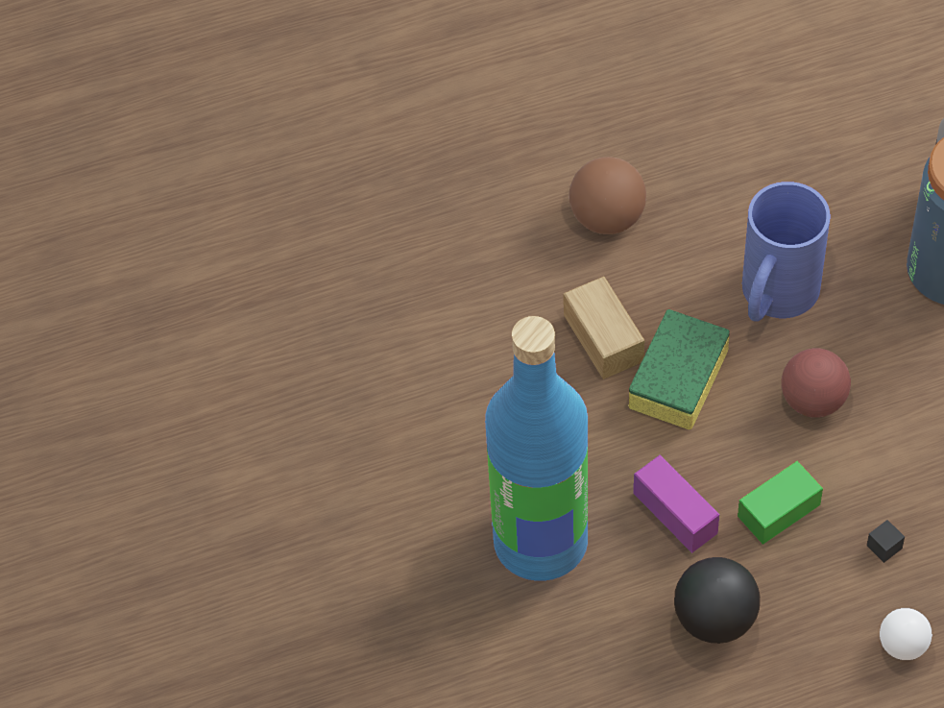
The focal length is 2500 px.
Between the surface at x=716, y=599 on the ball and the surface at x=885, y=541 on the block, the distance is 0.16 m.
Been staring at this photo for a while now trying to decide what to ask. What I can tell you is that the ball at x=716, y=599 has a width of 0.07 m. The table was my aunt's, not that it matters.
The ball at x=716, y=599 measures 0.07 m across.
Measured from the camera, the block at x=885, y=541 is 2.11 m away.
